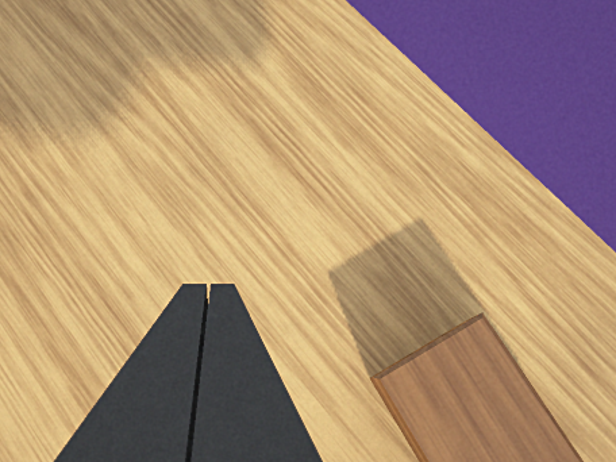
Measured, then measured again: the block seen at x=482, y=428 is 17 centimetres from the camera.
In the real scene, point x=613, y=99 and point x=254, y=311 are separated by 13.8 centimetres, point to point.
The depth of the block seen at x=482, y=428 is 17 centimetres.
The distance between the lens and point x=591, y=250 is 20.7 centimetres.
